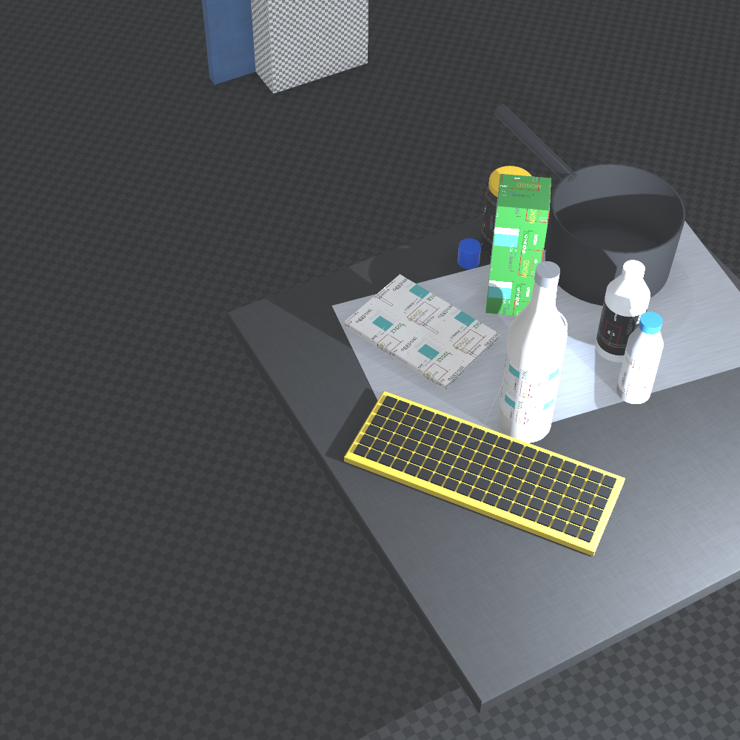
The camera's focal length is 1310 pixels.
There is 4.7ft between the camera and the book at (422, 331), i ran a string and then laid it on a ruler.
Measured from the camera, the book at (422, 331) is 4.7ft away.
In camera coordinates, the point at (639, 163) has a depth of 8.5ft.
